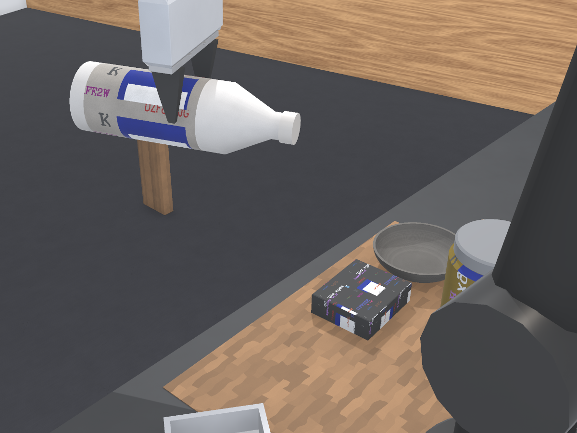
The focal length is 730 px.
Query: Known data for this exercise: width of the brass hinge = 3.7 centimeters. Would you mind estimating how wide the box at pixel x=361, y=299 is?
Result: 8.1 centimeters.
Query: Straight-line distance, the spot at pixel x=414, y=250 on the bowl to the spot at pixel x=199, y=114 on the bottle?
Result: 36.2 centimeters.
